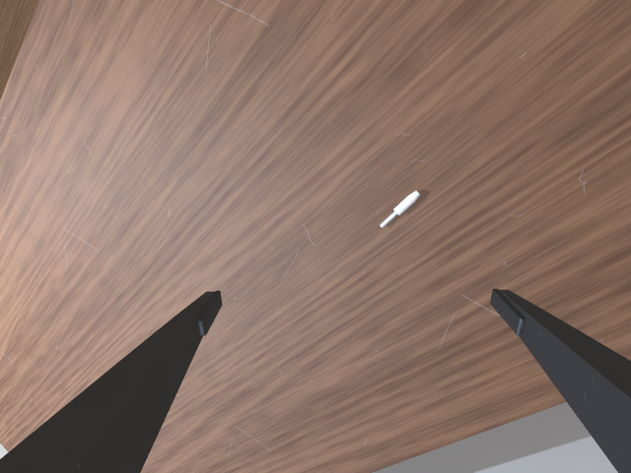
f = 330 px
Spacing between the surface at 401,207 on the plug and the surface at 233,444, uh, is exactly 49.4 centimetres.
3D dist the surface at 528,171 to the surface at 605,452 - 27.3 centimetres.
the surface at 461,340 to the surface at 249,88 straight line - 37.7 centimetres.
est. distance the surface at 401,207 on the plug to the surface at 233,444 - 49.4 centimetres.
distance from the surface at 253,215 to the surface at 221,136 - 10.3 centimetres.
